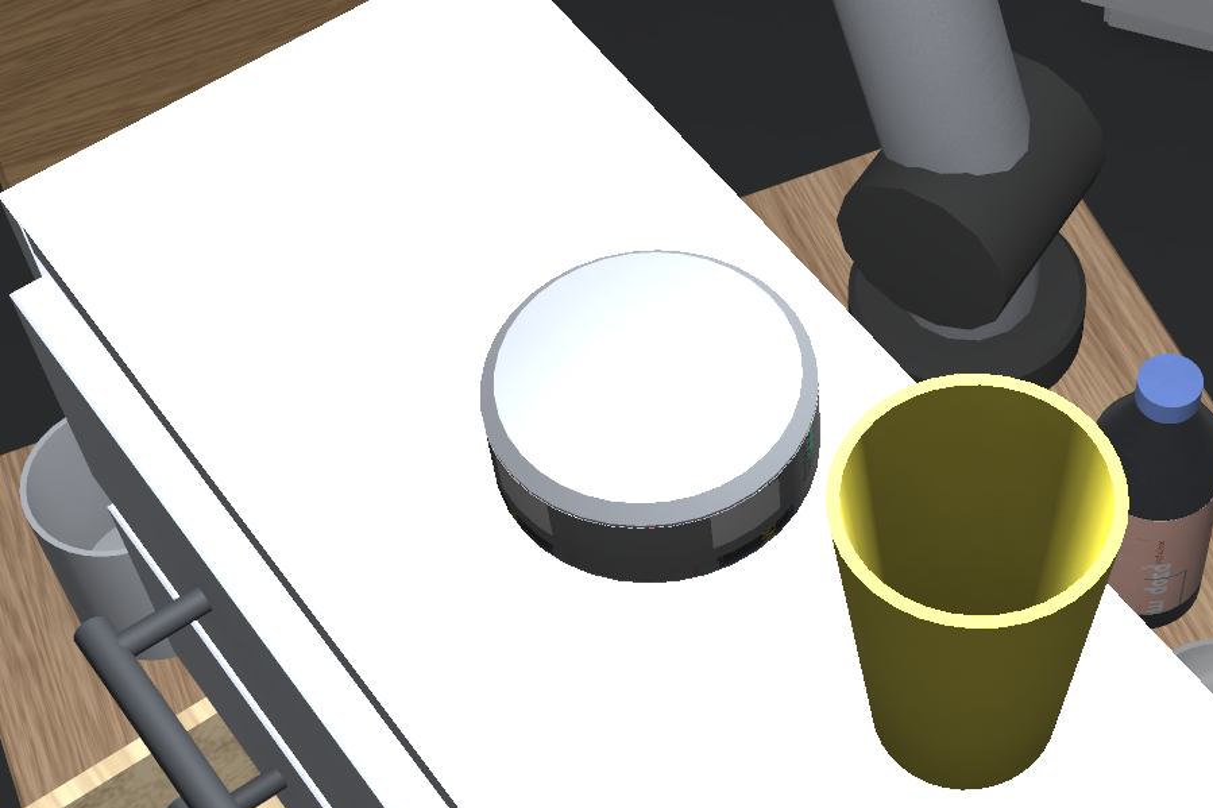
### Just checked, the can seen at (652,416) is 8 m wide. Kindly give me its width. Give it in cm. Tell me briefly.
8 m can't be right. It looks like about 8 cm.

